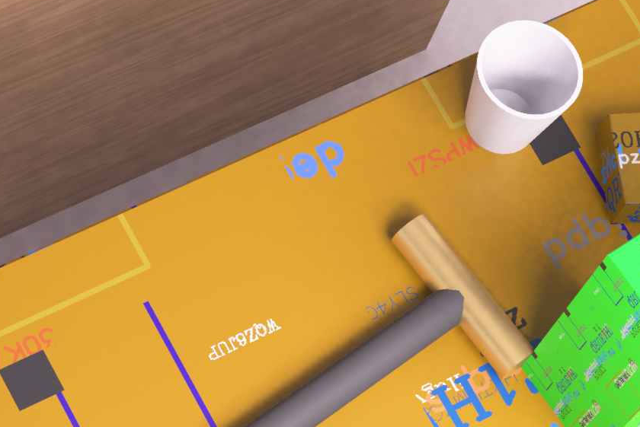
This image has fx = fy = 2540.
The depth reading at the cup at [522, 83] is 1.62m.
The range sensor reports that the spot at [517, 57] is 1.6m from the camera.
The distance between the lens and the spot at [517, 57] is 1.6m.
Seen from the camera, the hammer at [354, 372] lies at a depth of 1.52m.
